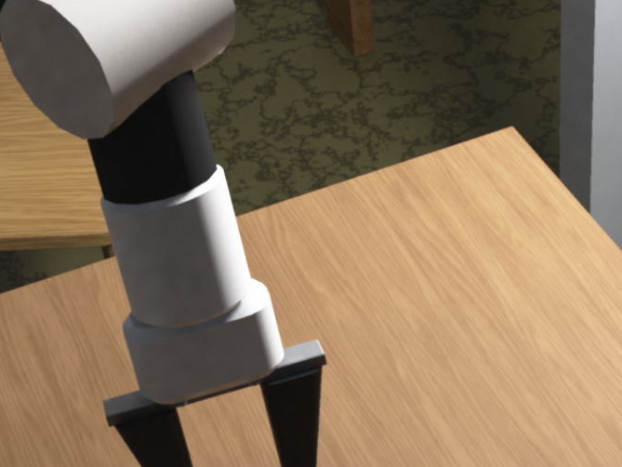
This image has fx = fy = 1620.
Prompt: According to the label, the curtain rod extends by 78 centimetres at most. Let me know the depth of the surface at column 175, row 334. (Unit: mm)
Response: 706 millimetres.

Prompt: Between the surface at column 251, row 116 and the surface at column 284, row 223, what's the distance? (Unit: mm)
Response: 1591 millimetres.

